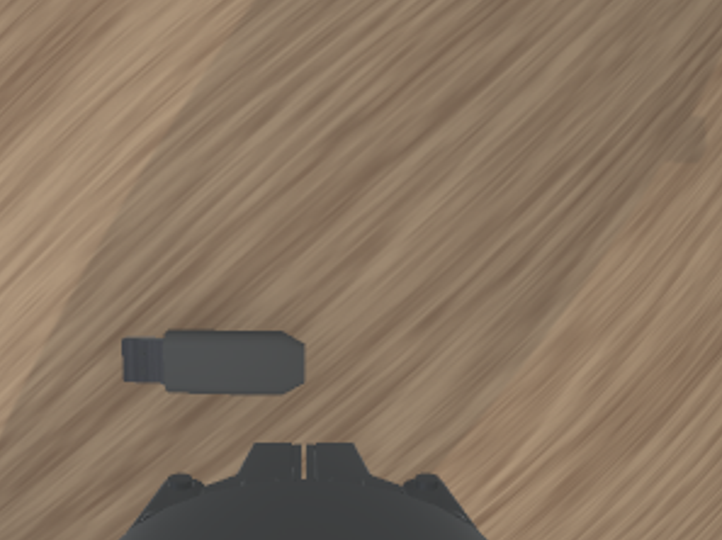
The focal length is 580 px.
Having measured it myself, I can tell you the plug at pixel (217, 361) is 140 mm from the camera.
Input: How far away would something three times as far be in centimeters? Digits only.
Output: 42
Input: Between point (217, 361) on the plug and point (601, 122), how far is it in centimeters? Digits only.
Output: 12.8
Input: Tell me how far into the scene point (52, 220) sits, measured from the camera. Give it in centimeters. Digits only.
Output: 13.9
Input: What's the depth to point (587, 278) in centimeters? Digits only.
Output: 16.2
